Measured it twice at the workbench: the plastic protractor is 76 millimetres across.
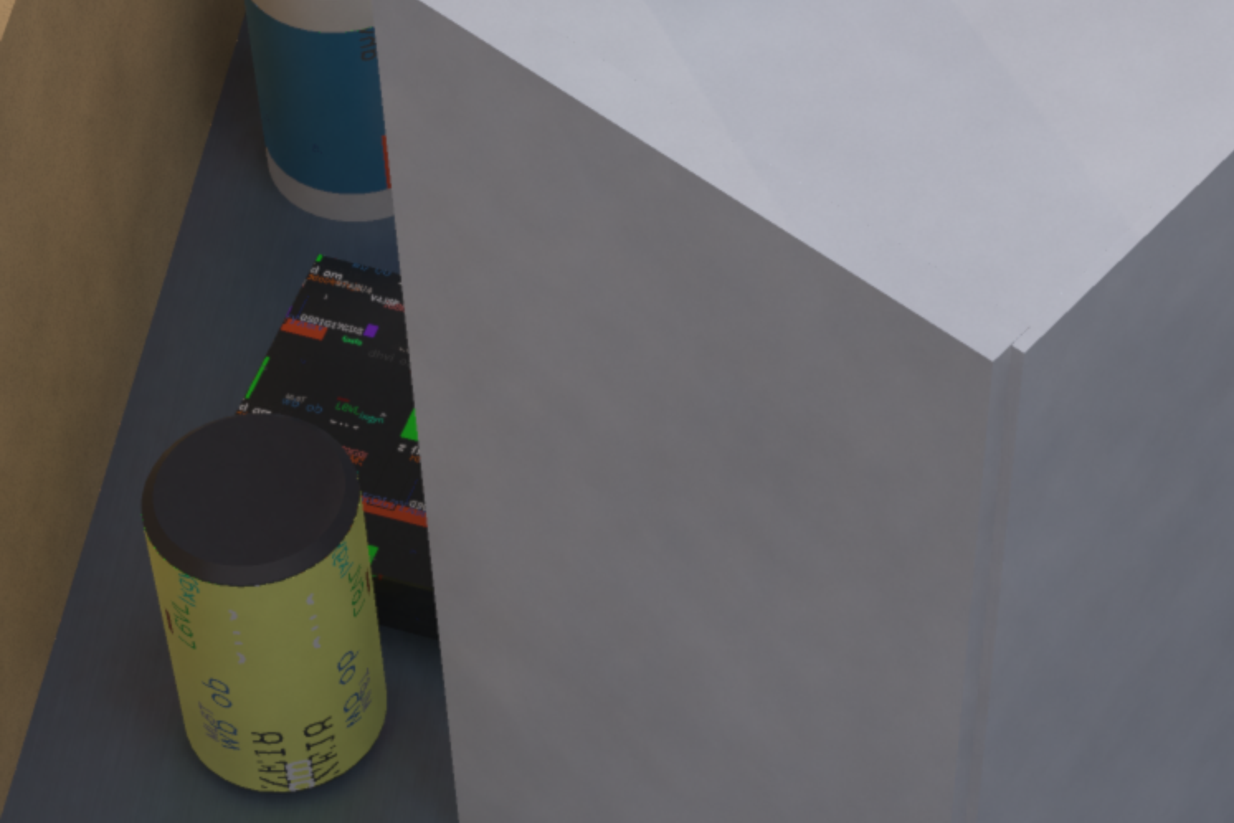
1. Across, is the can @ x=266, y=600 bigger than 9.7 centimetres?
No.
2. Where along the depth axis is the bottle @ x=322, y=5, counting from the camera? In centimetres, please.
122.7 centimetres.
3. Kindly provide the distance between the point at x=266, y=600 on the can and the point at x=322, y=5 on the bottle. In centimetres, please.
25.1 centimetres.
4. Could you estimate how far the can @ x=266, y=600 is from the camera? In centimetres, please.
106.8 centimetres.
